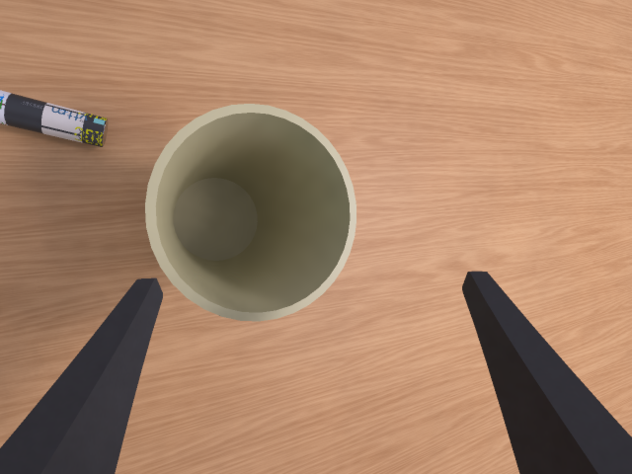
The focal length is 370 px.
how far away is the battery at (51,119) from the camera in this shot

about 16.7 centimeters

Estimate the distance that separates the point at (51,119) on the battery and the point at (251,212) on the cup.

about 10.2 centimeters

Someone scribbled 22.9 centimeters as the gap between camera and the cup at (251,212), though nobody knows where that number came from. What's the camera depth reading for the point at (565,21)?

about 34.1 centimeters

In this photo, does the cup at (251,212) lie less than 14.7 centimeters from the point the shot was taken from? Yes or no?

no

